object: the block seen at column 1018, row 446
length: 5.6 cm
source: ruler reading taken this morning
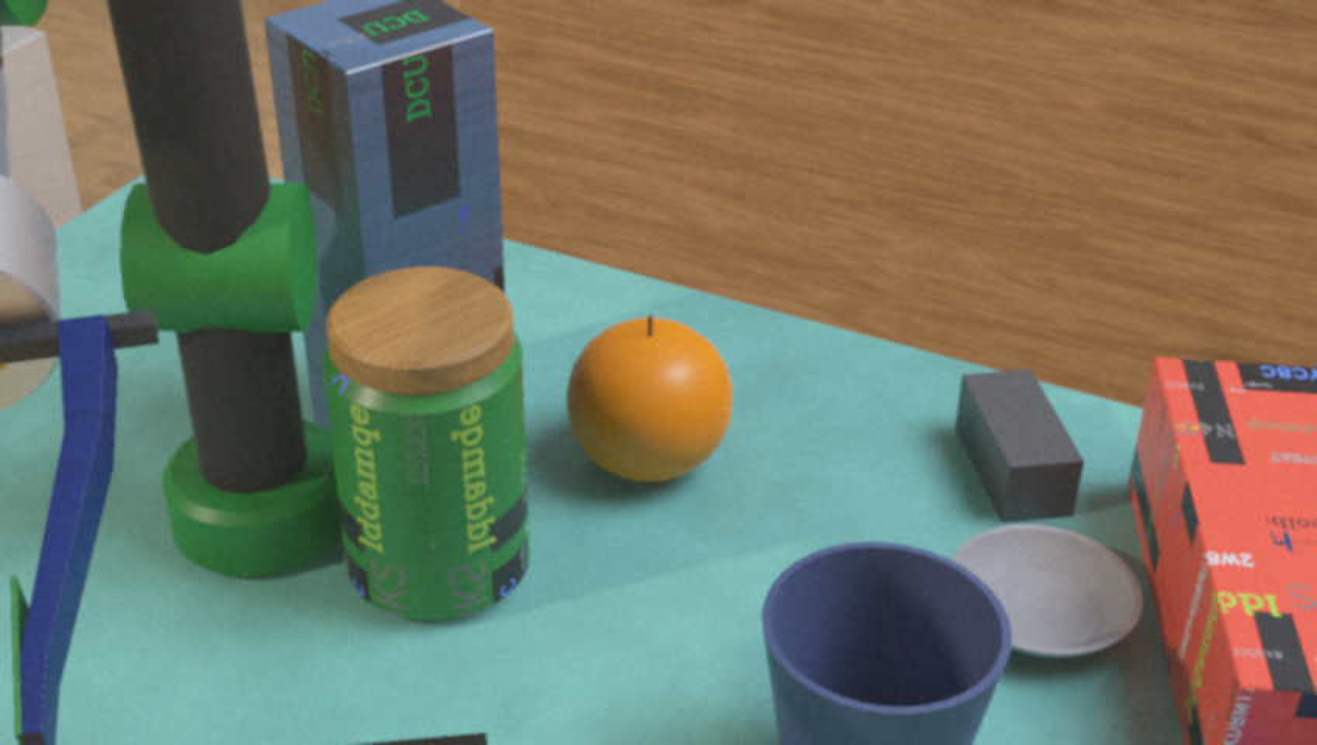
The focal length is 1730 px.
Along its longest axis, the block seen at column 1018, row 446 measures 5.6 cm.
